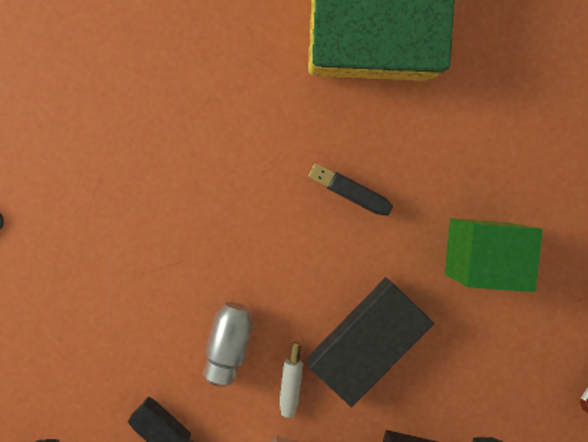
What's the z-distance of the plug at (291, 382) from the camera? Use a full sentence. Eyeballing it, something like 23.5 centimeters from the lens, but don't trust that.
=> The depth of the plug at (291, 382) is 29.7 centimeters.
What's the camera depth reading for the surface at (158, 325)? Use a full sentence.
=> Along the camera's viewing axis, the surface at (158, 325) is 30.2 centimeters out.
